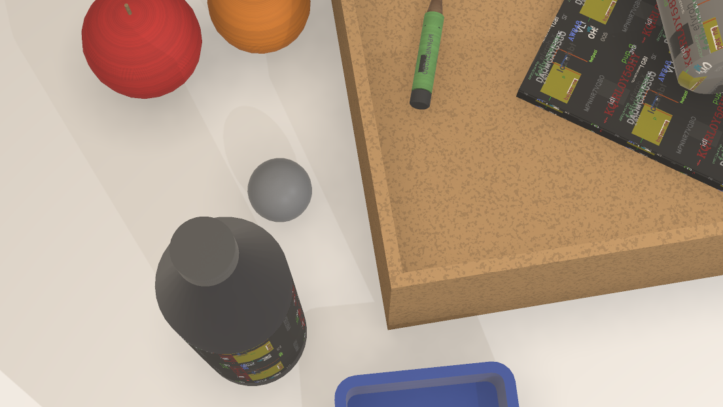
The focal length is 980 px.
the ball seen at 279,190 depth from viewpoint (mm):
634
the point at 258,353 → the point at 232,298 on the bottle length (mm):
72
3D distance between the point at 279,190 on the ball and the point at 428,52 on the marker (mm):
150
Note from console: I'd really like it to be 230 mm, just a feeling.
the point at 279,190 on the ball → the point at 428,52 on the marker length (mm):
150
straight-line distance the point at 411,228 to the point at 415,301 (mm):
98
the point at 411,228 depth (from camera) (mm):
666
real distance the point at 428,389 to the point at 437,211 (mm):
121
